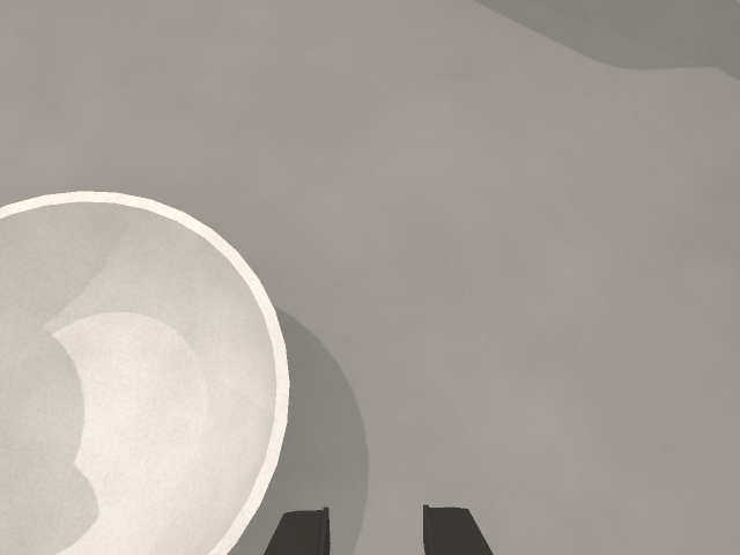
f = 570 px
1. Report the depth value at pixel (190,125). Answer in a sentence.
It's about 19.2 centimetres away.
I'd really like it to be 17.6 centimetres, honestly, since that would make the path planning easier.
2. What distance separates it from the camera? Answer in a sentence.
The camera is 19.2 centimetres from pixel (190,125).
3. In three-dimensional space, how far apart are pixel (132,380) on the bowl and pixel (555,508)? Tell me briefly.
approx 12.5 centimetres
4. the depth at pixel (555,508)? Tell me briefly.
Close to 15.9 centimetres.
